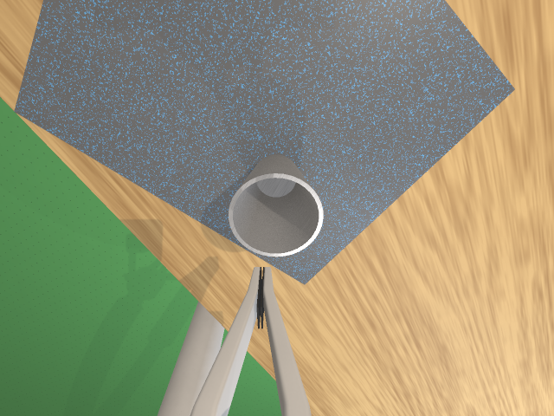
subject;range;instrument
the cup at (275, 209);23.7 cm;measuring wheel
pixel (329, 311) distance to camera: 33.9 cm
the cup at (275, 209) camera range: 23.7 cm
